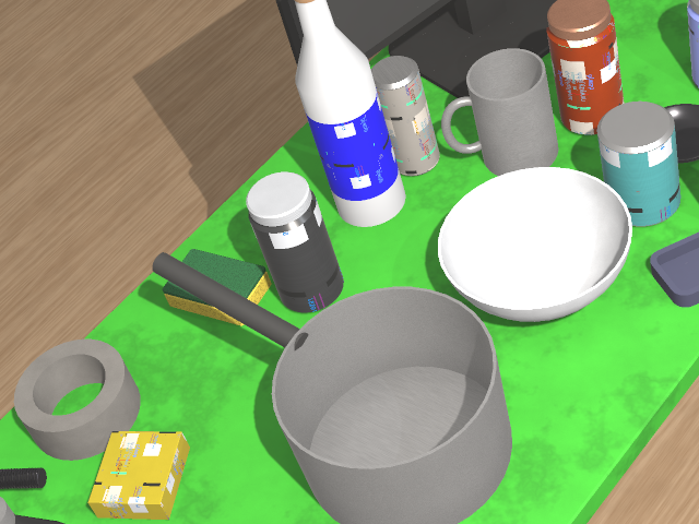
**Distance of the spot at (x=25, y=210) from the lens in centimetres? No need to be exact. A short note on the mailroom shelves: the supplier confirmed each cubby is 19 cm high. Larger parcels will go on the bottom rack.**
308

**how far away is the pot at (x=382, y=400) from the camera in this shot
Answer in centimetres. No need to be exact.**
137

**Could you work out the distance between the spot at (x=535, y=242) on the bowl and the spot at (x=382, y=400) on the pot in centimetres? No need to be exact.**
24

